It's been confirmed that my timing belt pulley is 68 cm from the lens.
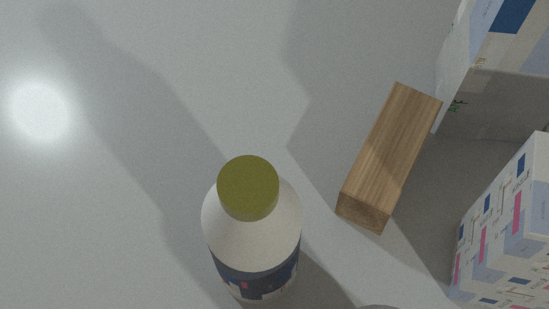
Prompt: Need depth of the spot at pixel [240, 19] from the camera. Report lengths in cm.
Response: Approximately 54.5 cm.

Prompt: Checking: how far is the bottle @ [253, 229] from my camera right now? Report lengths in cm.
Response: Approximately 33.3 cm.

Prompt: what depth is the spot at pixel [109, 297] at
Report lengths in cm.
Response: Approximately 45.8 cm.

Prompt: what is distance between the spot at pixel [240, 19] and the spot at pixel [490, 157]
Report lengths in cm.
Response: Approximately 22.4 cm.

